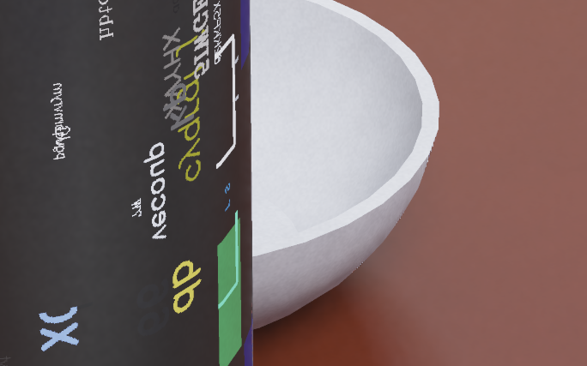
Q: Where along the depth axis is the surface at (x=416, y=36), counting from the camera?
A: Somewhere near 64.6 cm.
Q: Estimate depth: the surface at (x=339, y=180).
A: 57.7 cm or so.
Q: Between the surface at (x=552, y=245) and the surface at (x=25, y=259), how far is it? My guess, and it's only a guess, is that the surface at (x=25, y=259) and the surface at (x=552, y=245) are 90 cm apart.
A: approx 20.1 cm
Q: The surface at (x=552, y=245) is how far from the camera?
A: Estimated at 57.9 cm.
